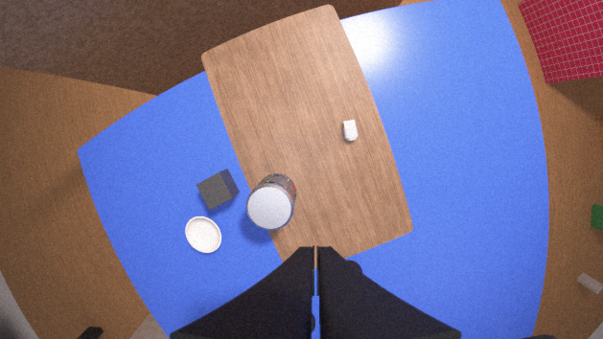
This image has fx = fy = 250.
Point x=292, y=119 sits 46.7 centimetres from the camera.
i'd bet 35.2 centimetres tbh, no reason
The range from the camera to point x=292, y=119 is 46.7 centimetres.
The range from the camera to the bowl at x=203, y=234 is 49.9 centimetres.
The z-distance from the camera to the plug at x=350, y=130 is 45 centimetres.
